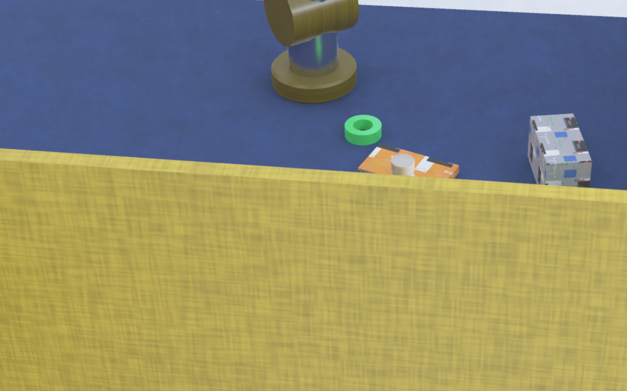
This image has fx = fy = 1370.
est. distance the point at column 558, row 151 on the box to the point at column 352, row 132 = 0.3 m
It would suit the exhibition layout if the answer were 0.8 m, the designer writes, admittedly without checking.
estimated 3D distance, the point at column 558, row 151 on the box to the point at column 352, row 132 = 0.3 m
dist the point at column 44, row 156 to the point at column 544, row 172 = 0.9 m
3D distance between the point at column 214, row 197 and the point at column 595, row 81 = 1.1 m
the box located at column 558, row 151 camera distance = 2 m
